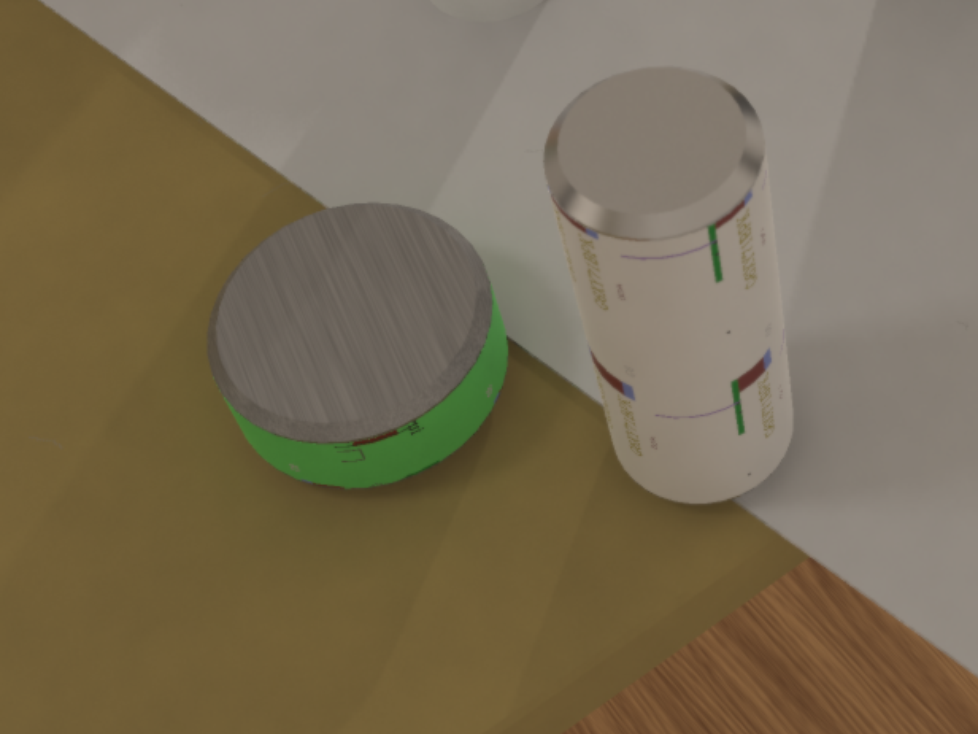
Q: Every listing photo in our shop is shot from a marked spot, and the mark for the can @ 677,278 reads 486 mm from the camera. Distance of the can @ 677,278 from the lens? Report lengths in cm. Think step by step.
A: Distance from the camera ≈ 48.6 cm (given)
No estimate is needed, so the answer is 48.6 cm.
